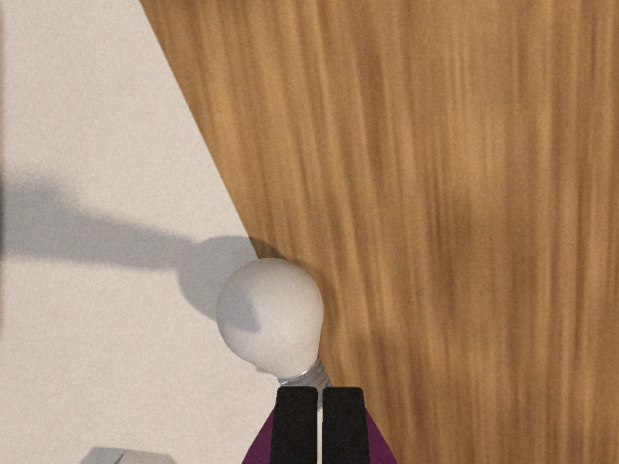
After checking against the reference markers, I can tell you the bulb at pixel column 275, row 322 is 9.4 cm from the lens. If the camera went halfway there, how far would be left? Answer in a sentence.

Going by the figure you gave, it's 4.7 cm.

